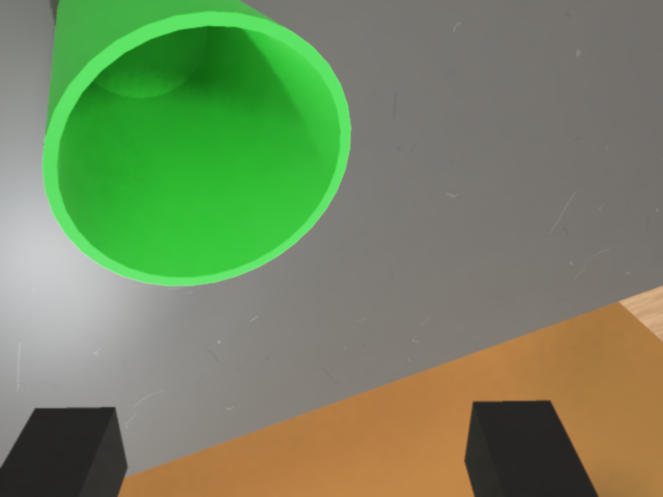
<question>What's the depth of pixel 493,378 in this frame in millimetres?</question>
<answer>816</answer>
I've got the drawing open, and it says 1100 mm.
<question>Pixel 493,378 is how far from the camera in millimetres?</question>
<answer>1100</answer>
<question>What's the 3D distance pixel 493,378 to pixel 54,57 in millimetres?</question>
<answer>1003</answer>
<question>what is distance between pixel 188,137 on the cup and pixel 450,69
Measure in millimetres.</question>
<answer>190</answer>
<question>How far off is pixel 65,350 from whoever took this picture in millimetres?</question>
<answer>414</answer>
